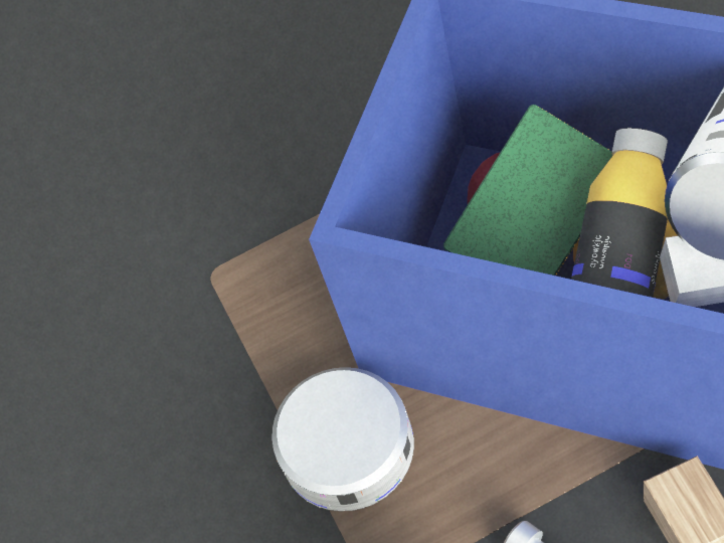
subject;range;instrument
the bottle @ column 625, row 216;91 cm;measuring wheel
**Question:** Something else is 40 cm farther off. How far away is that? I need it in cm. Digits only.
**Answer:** 131

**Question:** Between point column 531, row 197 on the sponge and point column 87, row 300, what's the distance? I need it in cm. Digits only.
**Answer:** 37

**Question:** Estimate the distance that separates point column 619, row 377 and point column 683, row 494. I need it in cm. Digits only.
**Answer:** 9

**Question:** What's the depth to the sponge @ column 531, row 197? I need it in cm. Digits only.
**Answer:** 97

